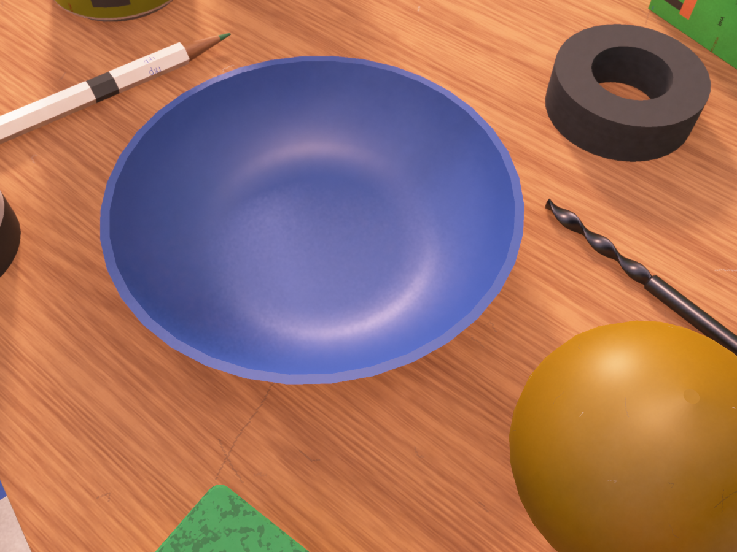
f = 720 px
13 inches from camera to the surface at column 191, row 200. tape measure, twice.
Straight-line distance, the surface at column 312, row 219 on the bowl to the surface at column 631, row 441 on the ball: 7 inches.
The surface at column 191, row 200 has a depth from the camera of 13 inches.
